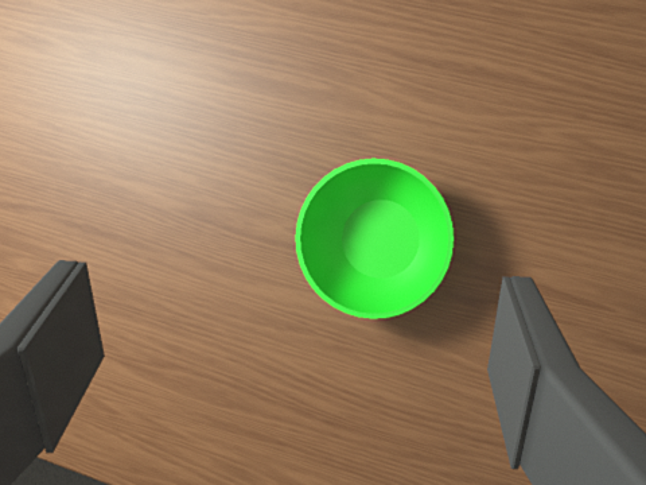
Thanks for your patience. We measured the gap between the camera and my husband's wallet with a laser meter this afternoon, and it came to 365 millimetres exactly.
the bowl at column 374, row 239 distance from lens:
428 millimetres
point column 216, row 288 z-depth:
458 millimetres
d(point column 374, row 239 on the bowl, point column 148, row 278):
163 millimetres
